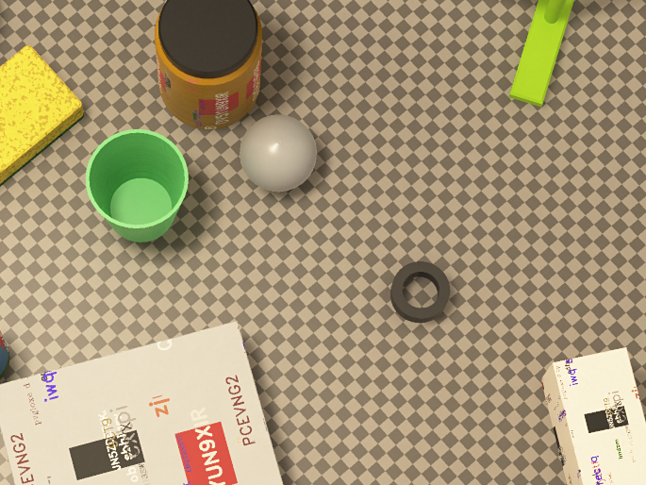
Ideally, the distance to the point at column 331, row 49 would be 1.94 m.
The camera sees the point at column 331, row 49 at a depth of 2.08 m.
